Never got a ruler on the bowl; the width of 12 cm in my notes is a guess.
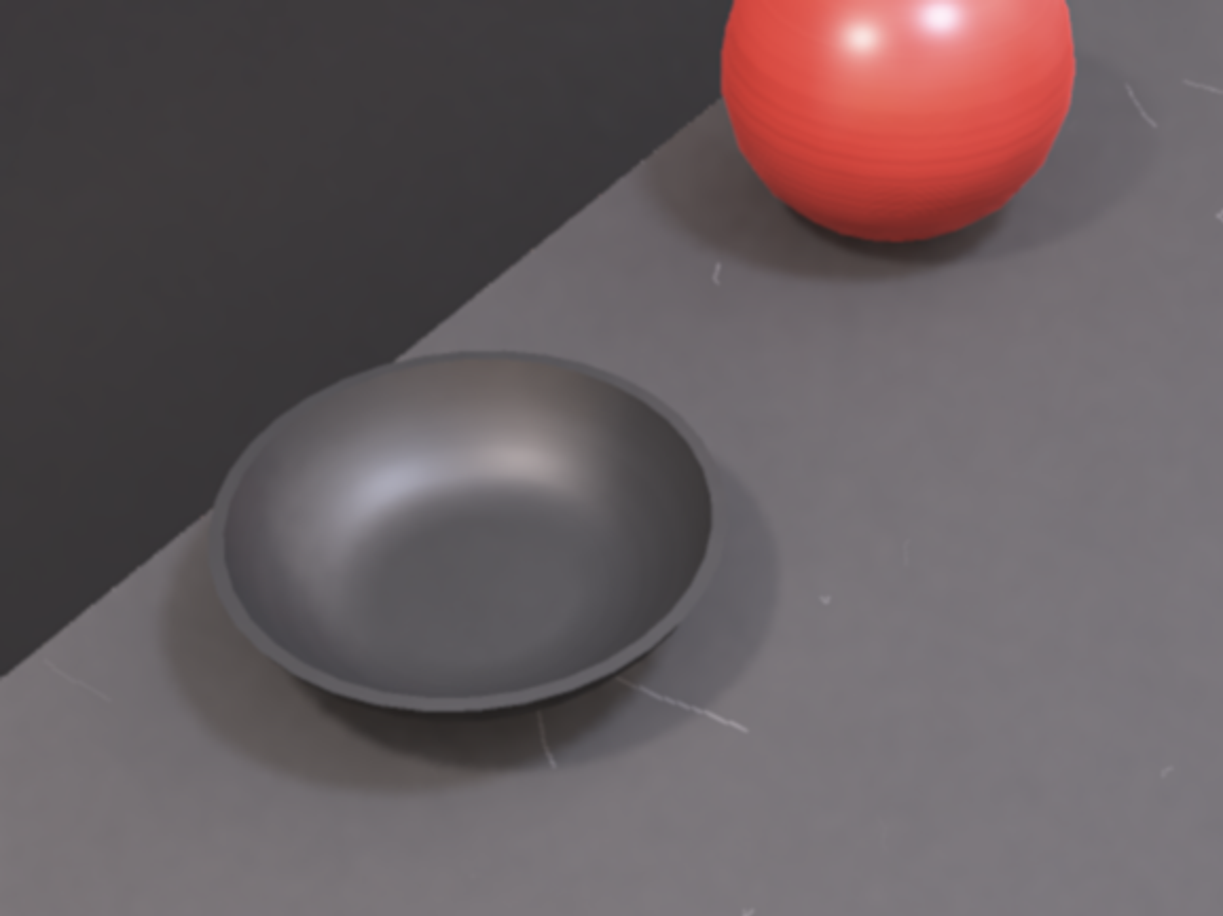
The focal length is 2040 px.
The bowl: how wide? Width-wise, the bowl comes in at 10.1 cm.
